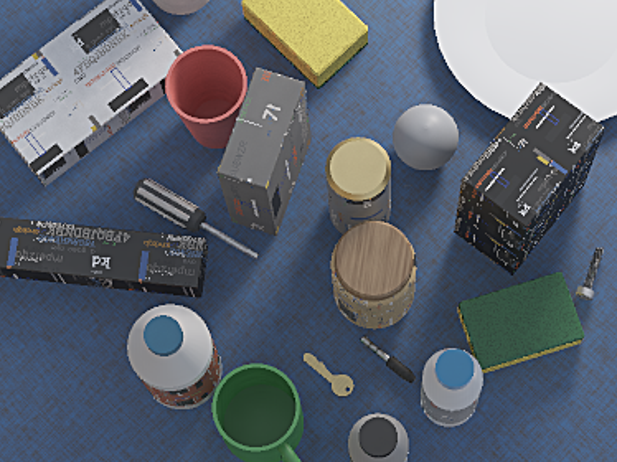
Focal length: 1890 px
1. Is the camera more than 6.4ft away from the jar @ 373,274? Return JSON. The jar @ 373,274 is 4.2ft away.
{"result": false}
